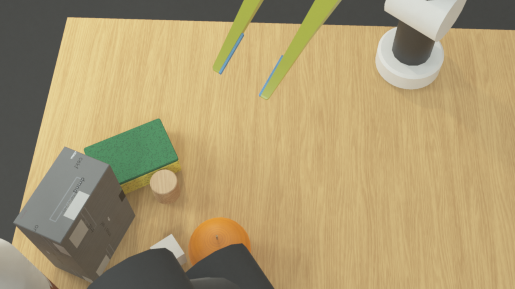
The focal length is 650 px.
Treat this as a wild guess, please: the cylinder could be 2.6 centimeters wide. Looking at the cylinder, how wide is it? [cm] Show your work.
Distance from the camera ≈ 85.1 cm
Opposite edges: (152, 191), (178, 182)
Span in pixels = √((178 − 152)² + (191 − 182)²) = 28 px
Actual span = distance from the camera × span in pixels ÷ focal length = 85.1 × 28 ÷ 650 = 3.7 cm
